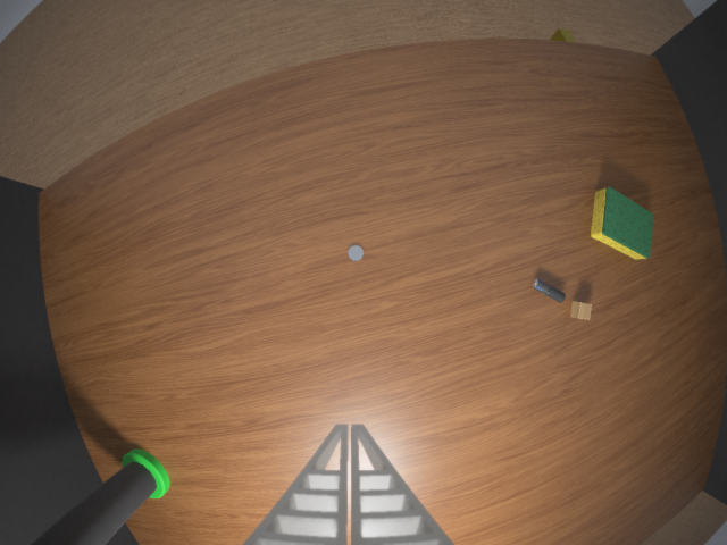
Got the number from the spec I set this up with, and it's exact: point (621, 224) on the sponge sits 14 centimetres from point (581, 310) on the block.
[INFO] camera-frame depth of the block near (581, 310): 35.1 centimetres.
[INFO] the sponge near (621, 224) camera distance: 34.4 centimetres.
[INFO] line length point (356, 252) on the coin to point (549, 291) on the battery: 24.9 centimetres.
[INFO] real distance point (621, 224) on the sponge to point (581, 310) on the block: 14 centimetres.
